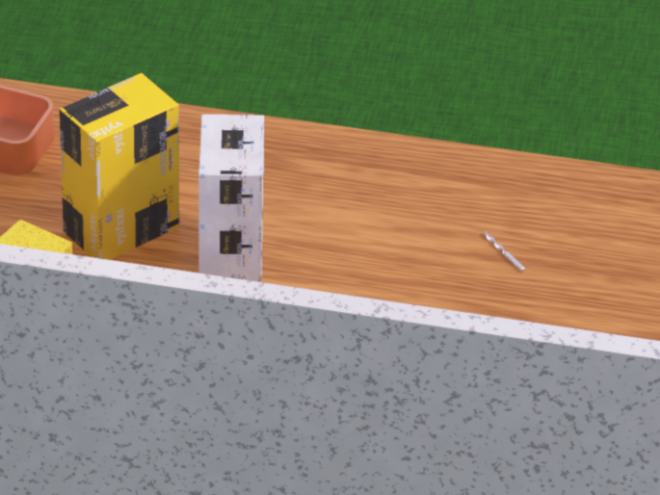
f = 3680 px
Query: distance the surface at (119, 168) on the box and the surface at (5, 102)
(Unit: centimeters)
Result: 26 centimeters.
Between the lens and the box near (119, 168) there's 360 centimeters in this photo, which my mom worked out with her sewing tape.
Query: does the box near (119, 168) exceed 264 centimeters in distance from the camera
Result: Yes.
